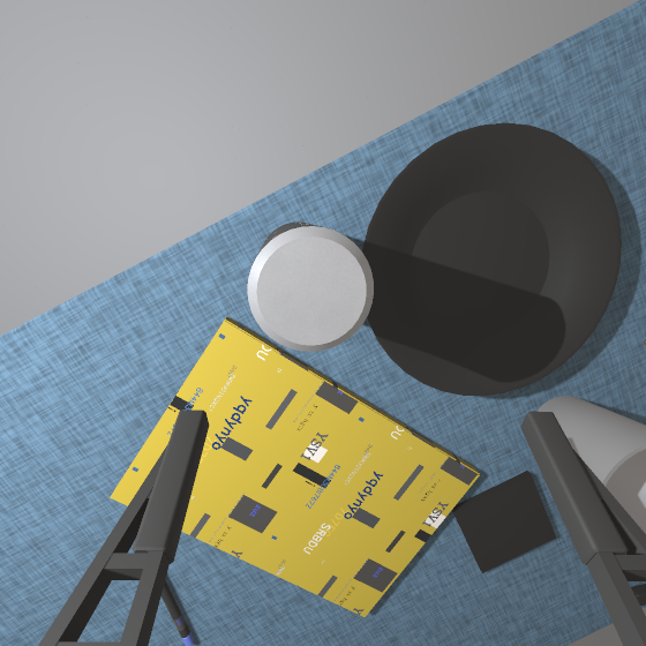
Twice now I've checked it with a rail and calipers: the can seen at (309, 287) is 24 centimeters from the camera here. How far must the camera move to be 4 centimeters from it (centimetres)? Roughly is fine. Going by the figure you gave, it's 20 centimeters.
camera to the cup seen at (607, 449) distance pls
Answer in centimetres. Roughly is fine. Depth: 38 centimeters.
